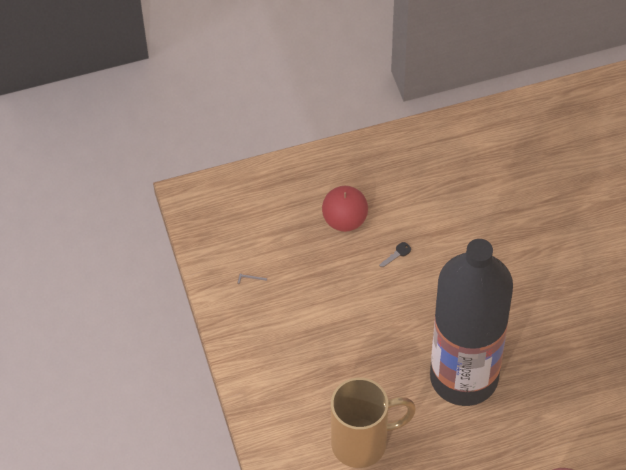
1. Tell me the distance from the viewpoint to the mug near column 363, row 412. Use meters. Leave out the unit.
2.39
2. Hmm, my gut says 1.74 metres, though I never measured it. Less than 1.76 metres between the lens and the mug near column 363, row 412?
Nope.
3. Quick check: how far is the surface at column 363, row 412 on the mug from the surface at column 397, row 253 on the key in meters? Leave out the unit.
0.25
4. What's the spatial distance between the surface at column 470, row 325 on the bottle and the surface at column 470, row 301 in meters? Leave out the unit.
0.04
